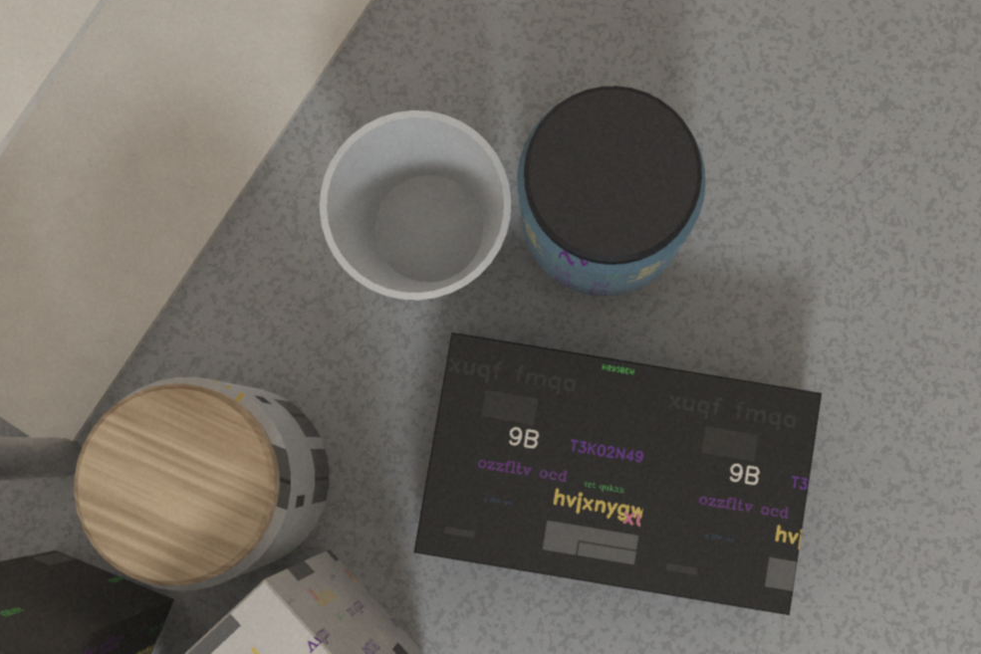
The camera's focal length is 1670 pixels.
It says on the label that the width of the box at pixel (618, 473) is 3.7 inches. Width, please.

3.7 inches

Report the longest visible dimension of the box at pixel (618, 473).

~6.3 inches

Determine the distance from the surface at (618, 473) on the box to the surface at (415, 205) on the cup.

~6.4 inches

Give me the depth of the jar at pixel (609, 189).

~25.6 inches

